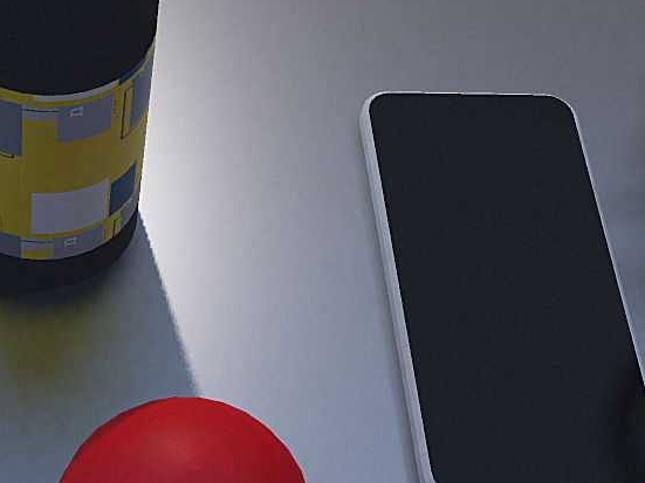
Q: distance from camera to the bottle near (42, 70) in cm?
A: around 42.8 centimeters
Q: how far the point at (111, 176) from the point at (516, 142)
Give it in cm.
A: around 15 centimeters
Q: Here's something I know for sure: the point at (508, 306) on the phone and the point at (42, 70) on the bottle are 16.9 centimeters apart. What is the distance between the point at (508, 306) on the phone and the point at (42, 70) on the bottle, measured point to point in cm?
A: 16.9 centimeters
